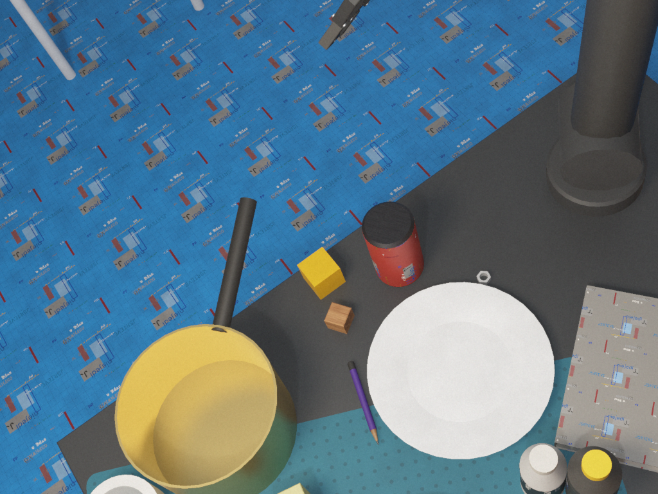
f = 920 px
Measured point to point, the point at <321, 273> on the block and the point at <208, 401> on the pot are 22 cm apart.
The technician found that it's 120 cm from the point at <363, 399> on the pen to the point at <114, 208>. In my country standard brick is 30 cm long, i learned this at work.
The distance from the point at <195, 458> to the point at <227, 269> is 25 cm.
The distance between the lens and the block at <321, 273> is 122 cm.
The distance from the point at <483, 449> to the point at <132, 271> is 120 cm.
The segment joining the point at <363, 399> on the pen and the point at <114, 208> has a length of 120 cm.
